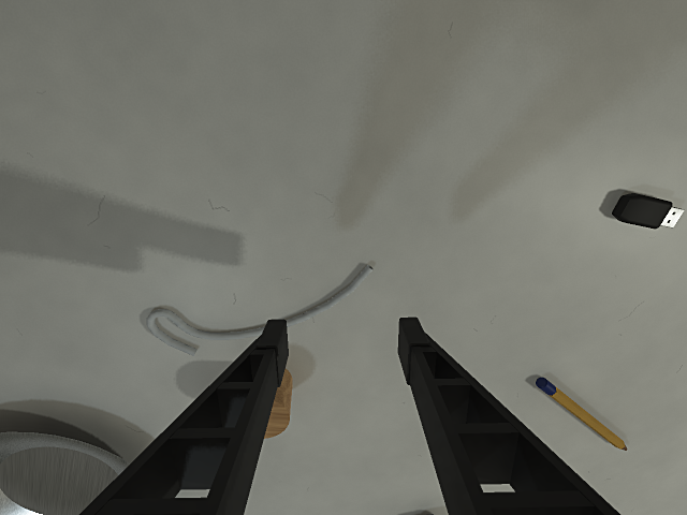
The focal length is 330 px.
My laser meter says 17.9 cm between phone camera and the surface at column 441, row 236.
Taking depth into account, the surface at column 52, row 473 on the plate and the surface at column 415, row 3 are 35.5 cm apart.
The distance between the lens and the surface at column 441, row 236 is 17.9 cm.
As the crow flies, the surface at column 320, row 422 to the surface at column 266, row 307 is 10.1 cm.
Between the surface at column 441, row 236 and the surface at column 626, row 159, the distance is 10.1 cm.
